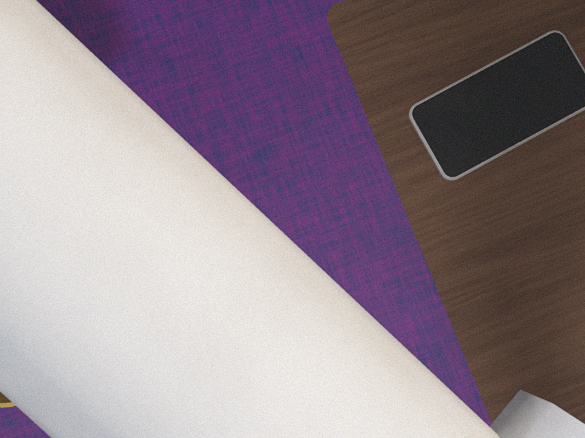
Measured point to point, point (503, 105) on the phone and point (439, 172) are 73 millimetres apart.
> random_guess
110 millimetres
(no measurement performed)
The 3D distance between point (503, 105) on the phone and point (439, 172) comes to 73 millimetres.
